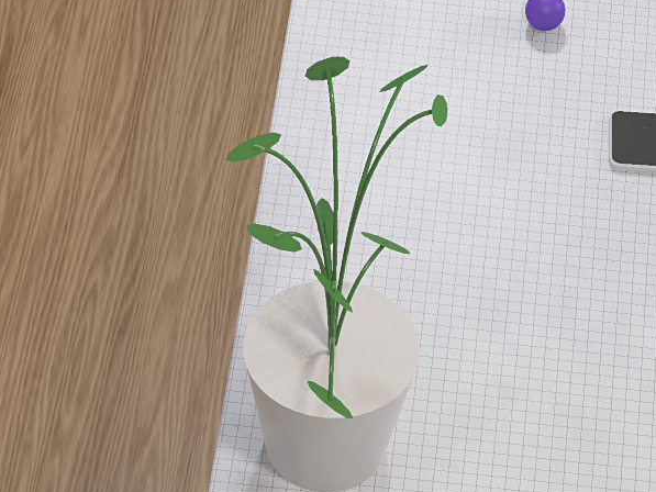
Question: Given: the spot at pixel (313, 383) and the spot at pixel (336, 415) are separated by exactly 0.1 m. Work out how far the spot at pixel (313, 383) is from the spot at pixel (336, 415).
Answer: 0.1 m

